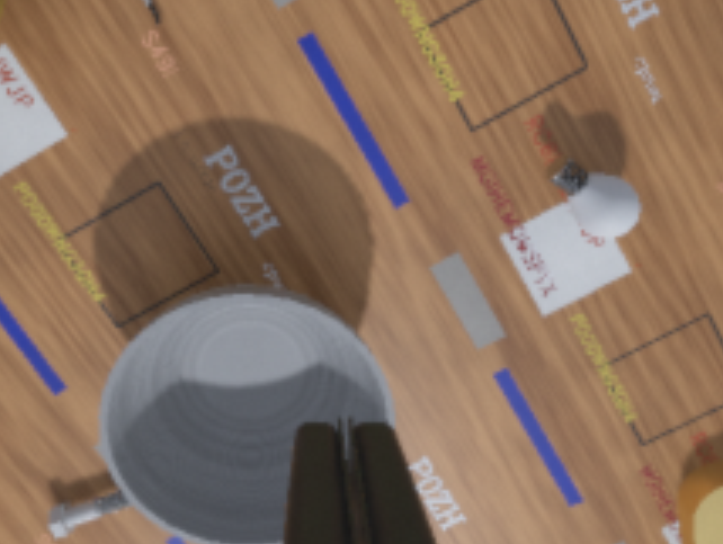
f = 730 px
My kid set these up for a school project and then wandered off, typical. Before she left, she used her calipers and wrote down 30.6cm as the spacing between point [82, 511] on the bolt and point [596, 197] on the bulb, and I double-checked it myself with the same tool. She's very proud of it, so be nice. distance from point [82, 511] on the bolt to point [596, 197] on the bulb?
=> It comes to 30.6cm.
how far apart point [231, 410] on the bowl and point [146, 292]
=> Straight line: 7.7cm.
